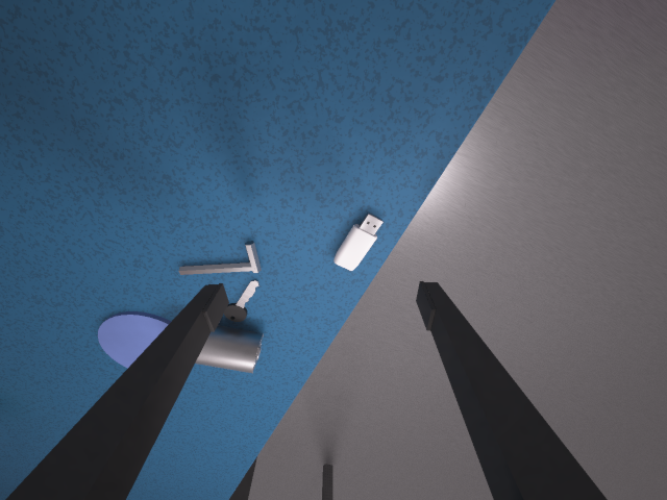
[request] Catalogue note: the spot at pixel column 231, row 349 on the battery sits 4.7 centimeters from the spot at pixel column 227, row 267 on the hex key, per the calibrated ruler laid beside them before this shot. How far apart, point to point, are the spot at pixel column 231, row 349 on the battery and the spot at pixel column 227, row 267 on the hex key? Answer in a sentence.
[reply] It comes to 4.7 centimeters.
